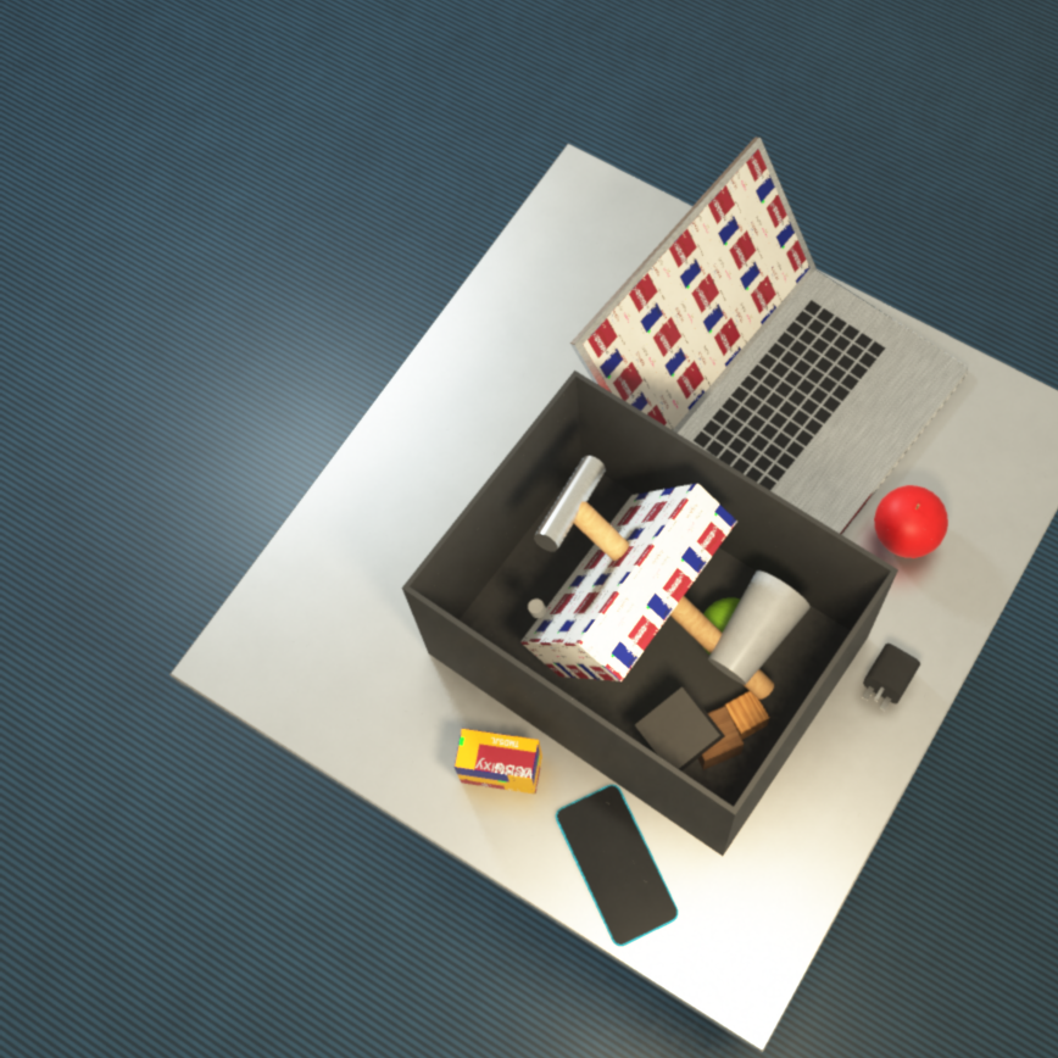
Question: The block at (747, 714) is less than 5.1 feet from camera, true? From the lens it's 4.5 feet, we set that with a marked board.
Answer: yes

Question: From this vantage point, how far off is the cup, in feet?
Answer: 4.3 feet.

